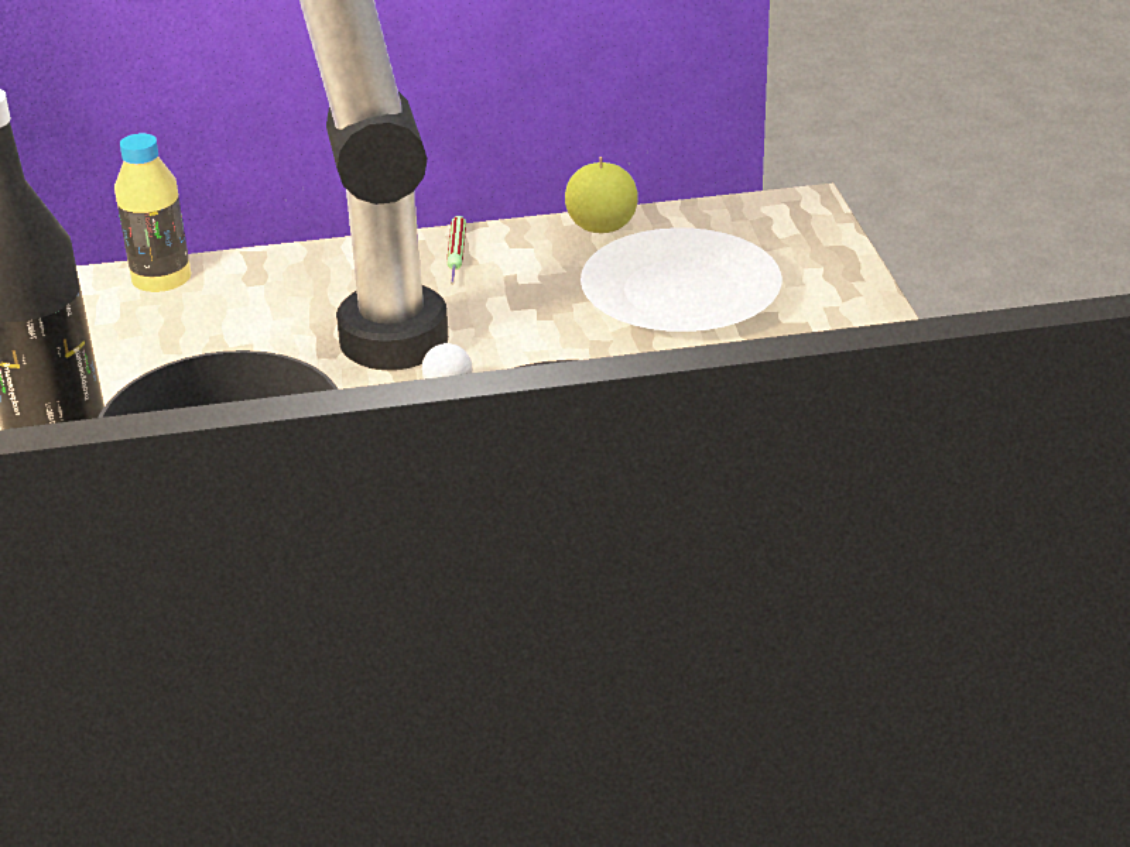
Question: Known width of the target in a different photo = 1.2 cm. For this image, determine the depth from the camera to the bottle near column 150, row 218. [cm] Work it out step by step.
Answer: Real size: about 4.9 cm
Opposite edges: (120, 217), (179, 207)
Size in pixels = sqrt((179 - 120)^2 + (217 - 207)^2) = 60 px
Focal length: about 1900 px
Distance from the camera = focal length * real size / size in pixels = 1900 * 4.9 / 60 = 155.2 cm
